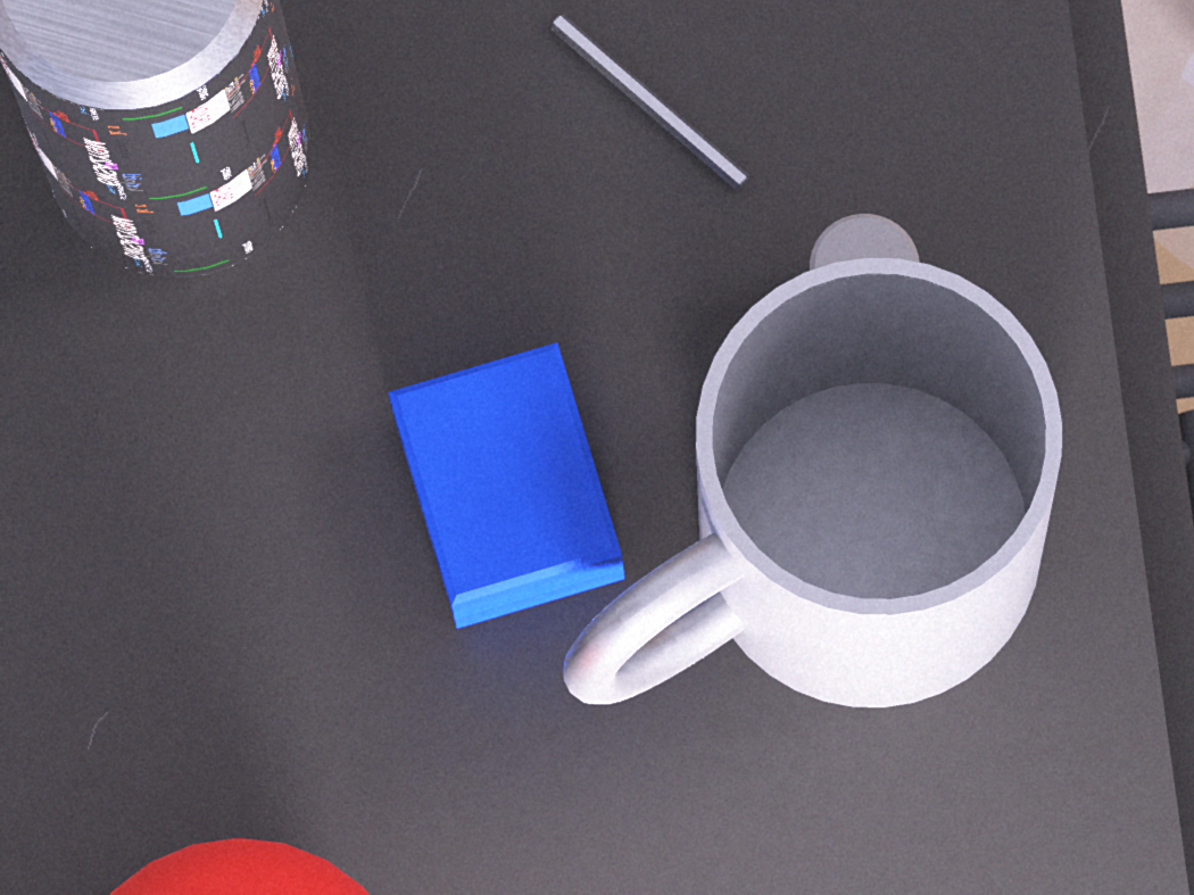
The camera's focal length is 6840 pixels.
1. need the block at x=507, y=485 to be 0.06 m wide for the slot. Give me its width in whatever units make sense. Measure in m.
0.03 m
